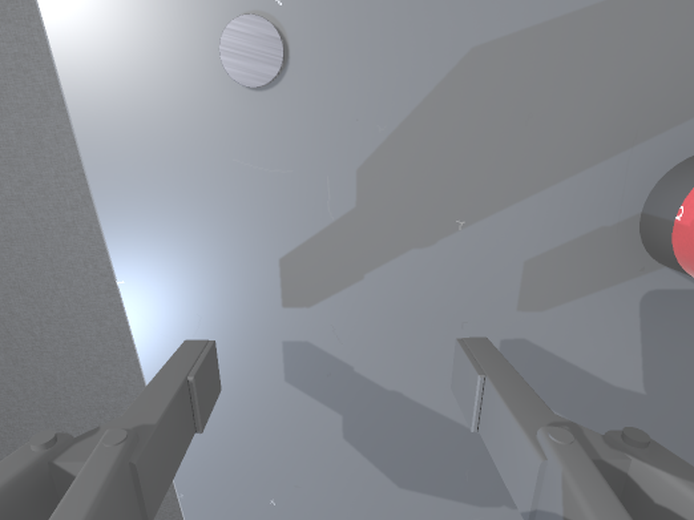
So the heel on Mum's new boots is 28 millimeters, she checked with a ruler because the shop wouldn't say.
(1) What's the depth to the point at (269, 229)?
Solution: 145 millimeters
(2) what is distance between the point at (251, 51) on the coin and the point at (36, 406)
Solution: 1493 millimeters
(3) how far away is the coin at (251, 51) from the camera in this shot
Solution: 126 millimeters
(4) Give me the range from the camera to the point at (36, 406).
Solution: 1161 millimeters
